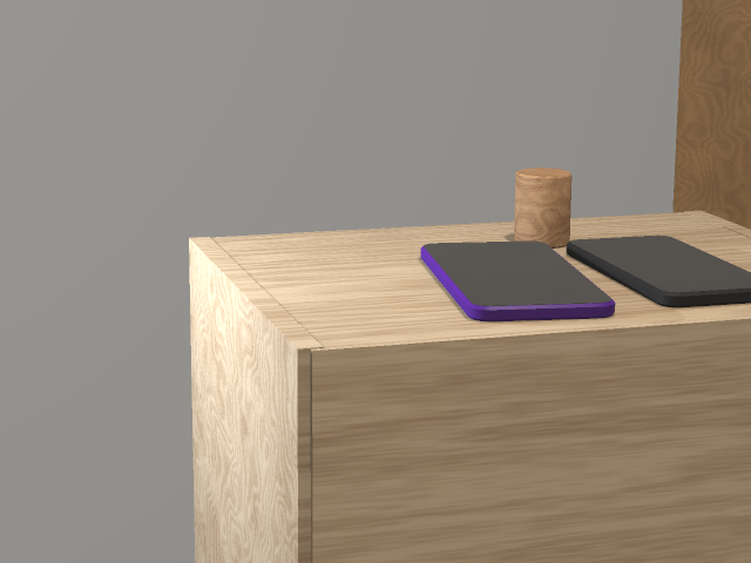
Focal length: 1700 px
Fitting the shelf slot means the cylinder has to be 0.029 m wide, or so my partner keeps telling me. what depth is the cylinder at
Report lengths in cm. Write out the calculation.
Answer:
Physical size ≈ 3.4 cm
Endpoints: (516, 207), (571, 208)
Size in pixels = √((571 - 516)² + (208 - 207)²) = 55 px
Distance = focal length · physical size / size in pixels = 1700 · 3.4 / 55 = 105.1 cm
